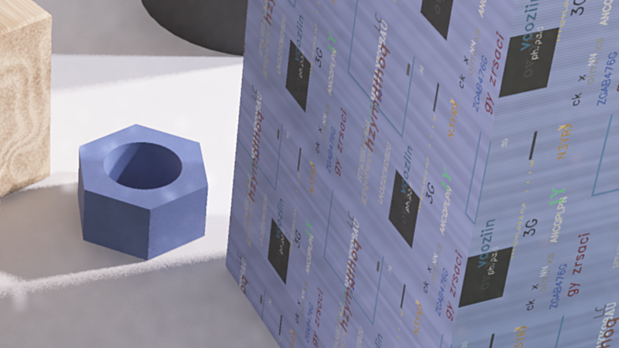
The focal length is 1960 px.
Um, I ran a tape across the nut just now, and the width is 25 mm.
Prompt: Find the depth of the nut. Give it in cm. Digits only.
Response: 37.4

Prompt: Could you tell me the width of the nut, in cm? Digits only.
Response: 2.5

